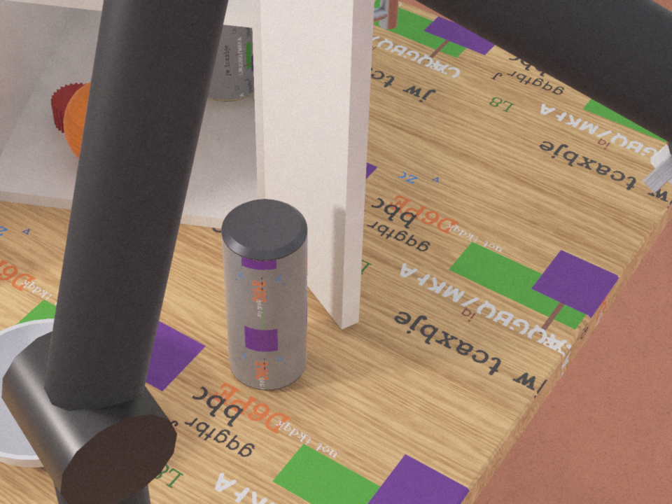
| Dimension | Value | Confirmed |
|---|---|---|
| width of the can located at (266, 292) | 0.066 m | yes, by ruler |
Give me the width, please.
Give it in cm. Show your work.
Actual size = 6.6 cm (from the question)
There's nothing to calculate: the width is 6.6 cm.
